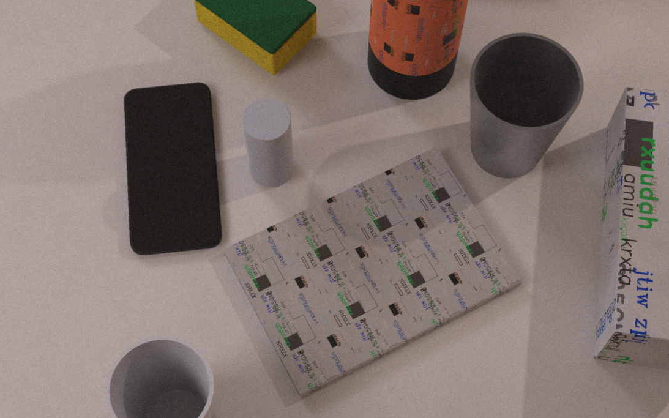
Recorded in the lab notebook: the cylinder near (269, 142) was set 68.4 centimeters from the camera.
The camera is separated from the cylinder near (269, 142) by 68.4 centimeters.
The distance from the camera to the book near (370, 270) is 71.1 centimeters.
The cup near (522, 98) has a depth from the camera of 74.3 centimeters.
